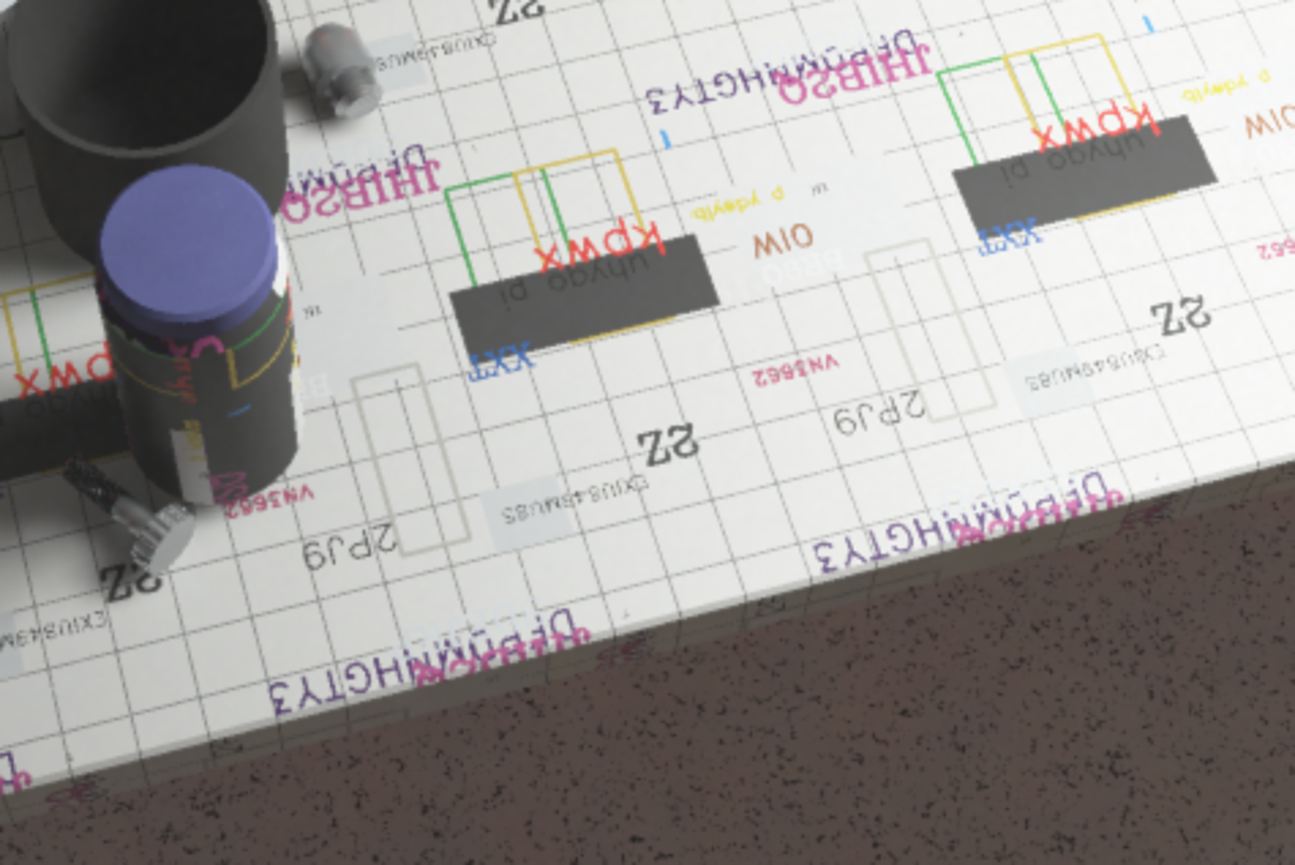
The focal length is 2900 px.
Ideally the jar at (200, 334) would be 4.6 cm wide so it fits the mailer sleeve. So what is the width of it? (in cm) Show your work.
Depth ≈ 90.1 cm
Edge pixels: (111, 350), (294, 319)
Size in the image = √((294 − 111)² + (350 − 319)²) = 186 px
Physical size = depth × size in the image / focal length = 90.1 × 186 / 2900 = 5.8 cm
